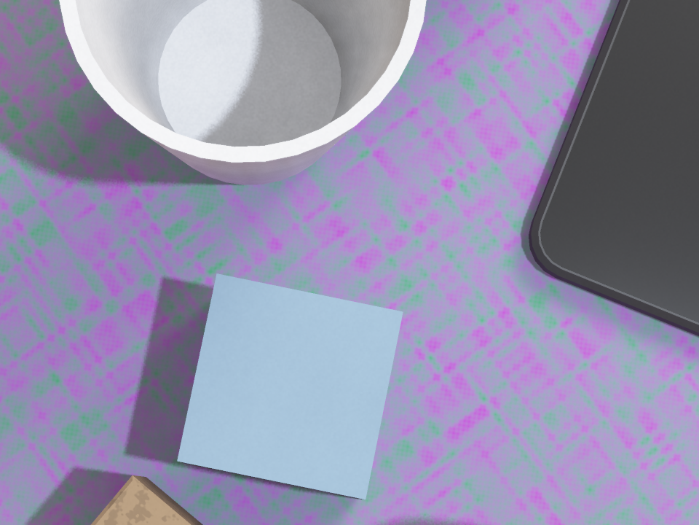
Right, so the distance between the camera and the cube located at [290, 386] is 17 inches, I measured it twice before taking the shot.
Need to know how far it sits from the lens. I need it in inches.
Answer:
17 inches.
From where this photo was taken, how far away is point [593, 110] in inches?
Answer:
18.7 inches.
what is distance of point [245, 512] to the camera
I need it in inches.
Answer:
18.5 inches.
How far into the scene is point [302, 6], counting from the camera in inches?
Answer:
18.8 inches.
